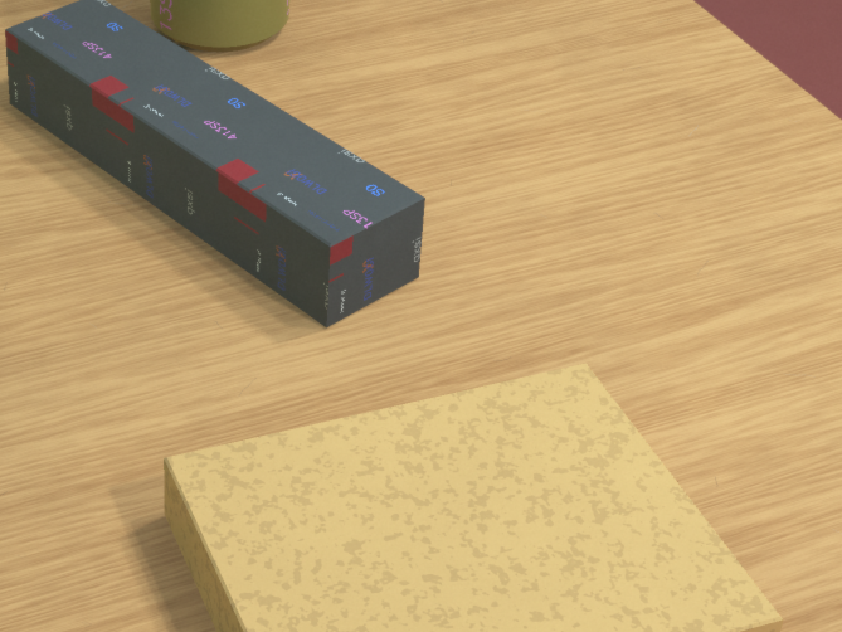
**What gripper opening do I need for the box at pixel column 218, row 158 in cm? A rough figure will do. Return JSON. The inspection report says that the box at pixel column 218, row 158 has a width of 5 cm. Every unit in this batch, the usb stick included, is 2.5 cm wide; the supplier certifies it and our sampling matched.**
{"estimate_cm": 5}

